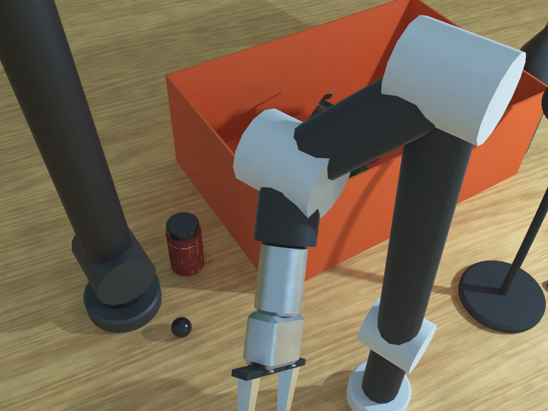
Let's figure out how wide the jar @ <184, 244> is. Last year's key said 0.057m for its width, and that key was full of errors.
0.058m
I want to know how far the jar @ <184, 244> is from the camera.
1.048m
